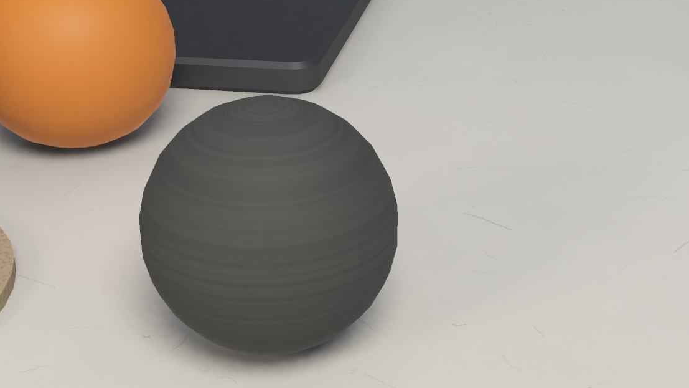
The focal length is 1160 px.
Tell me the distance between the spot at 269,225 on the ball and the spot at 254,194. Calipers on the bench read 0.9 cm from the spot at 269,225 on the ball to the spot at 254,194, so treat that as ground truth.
0.9 cm.

